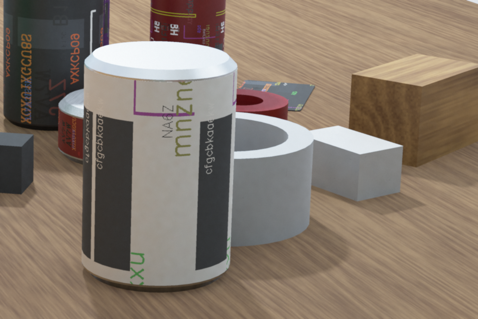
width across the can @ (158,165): 7 cm
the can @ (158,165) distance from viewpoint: 77 cm
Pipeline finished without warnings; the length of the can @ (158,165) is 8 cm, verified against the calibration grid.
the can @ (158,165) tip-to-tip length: 8 cm
